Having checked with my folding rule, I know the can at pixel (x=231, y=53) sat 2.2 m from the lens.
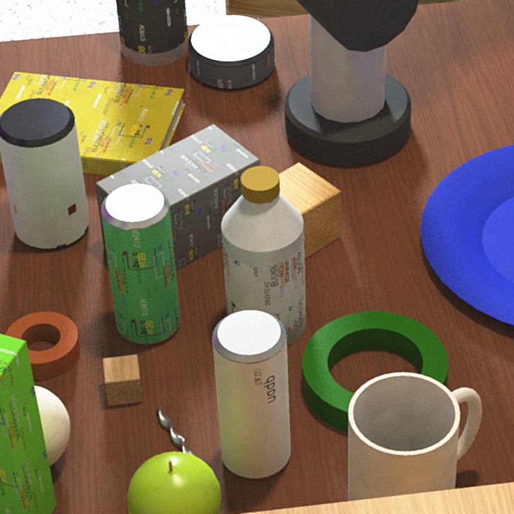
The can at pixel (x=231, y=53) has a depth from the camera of 2.2 m.
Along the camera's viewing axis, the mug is 1.7 m out.
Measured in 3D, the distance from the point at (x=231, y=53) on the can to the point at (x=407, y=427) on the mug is 0.7 m.
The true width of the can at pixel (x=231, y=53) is 0.1 m.
